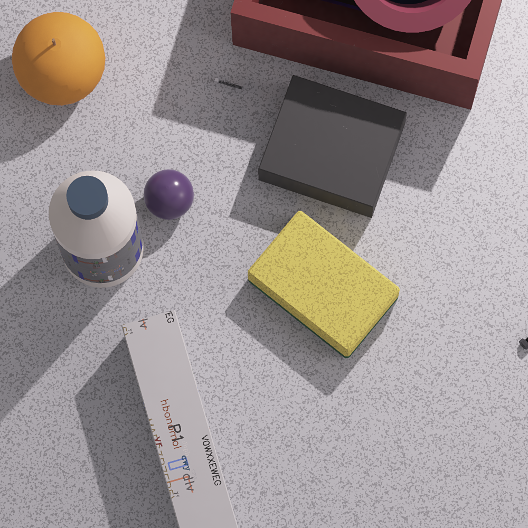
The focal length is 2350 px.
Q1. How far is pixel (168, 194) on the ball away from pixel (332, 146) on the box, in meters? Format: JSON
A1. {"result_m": 0.13}

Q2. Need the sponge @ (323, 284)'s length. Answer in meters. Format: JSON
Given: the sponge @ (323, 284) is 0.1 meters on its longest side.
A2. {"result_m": 0.1}

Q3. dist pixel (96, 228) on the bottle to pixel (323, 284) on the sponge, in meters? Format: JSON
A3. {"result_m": 0.19}

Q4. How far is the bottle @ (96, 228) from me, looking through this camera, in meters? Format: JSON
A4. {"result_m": 1.68}

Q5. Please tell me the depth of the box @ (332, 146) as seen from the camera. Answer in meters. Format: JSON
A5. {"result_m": 1.78}

